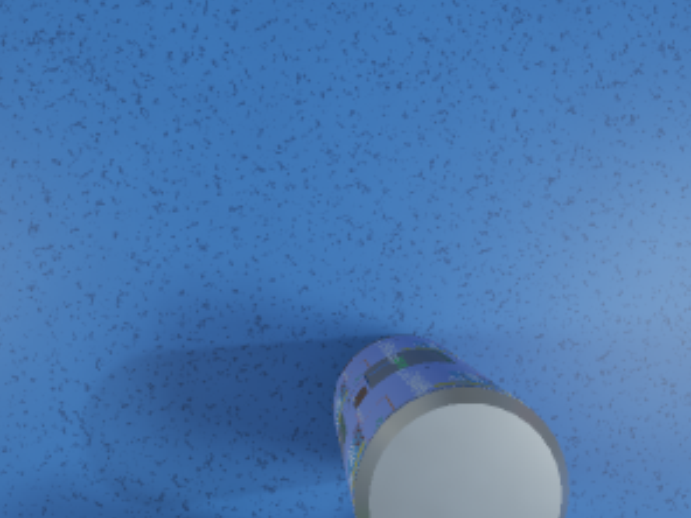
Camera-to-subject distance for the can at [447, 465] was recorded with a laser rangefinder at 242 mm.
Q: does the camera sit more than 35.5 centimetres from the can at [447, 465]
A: No
